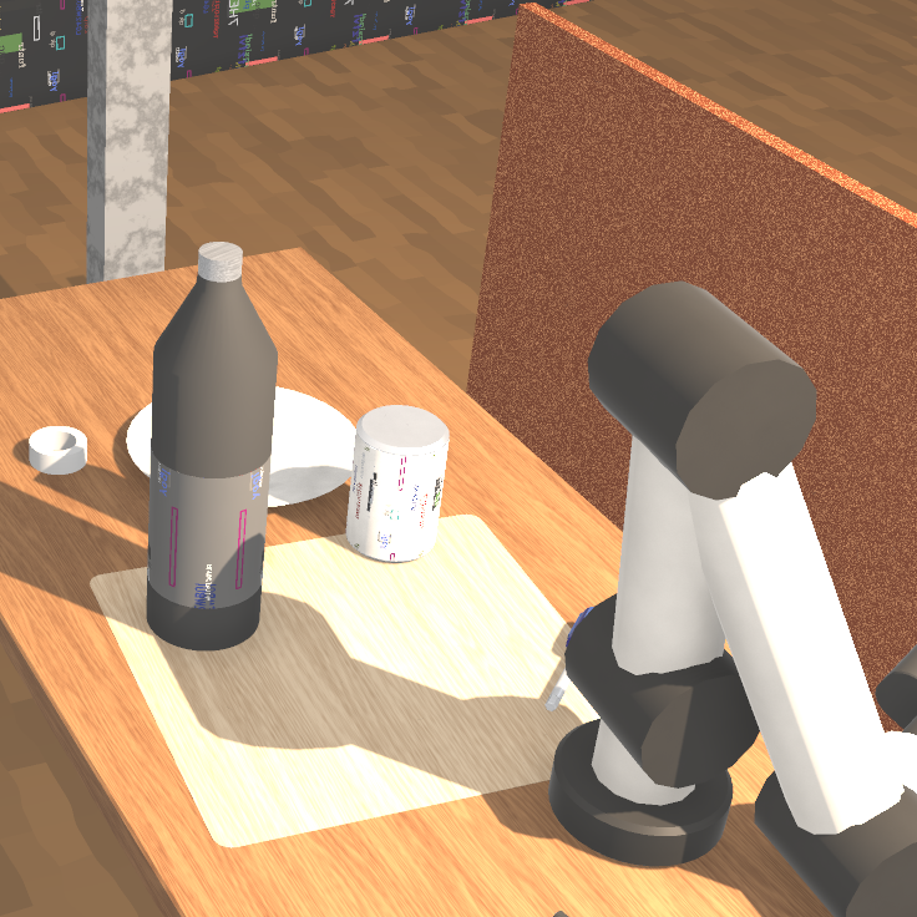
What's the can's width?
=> 7 cm
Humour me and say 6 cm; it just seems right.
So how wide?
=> 7 cm
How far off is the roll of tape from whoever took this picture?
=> 161 cm
